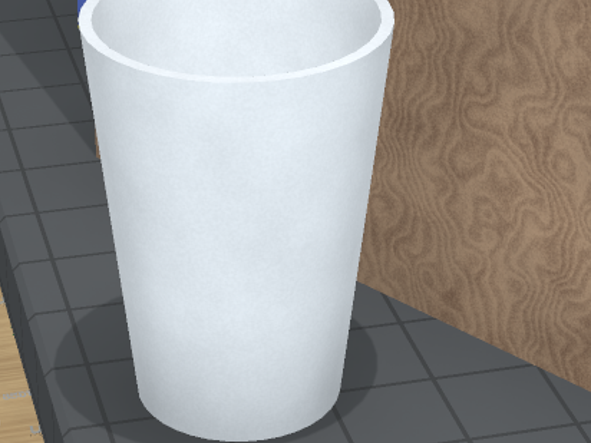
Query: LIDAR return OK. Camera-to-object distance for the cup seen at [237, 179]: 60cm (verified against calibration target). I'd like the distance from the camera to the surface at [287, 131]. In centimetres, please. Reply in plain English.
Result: Depth: 59.4cm.
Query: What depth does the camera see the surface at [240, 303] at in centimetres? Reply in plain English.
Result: The camera is 62.4cm from the surface at [240, 303].
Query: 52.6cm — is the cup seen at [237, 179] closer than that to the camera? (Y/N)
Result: N
